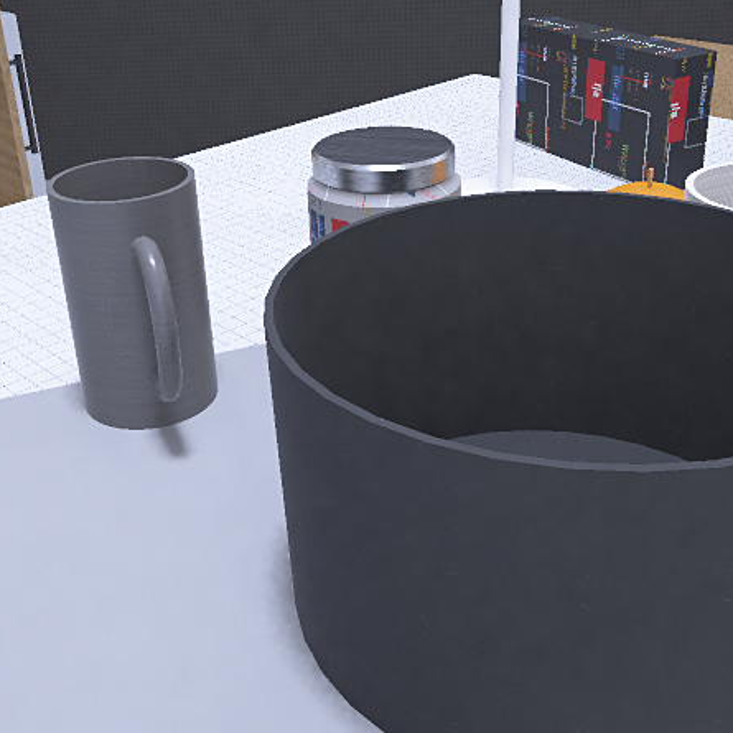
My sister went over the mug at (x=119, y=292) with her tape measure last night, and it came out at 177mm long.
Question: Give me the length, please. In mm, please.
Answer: 177

